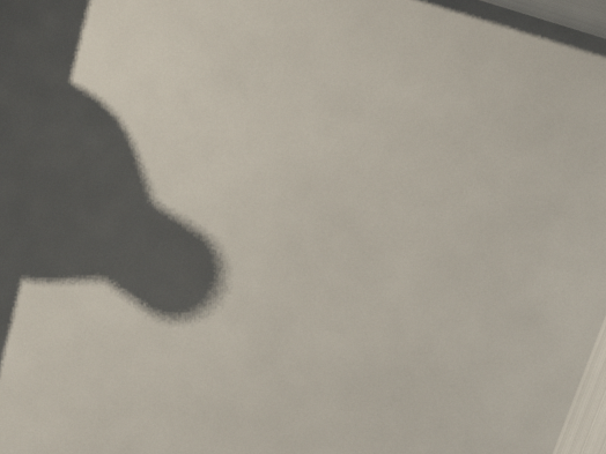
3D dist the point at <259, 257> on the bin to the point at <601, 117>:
148 mm.
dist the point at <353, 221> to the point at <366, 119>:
41 mm.
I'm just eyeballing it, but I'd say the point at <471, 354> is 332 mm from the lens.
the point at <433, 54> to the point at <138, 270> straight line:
148 mm.
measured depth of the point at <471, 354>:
314 mm.
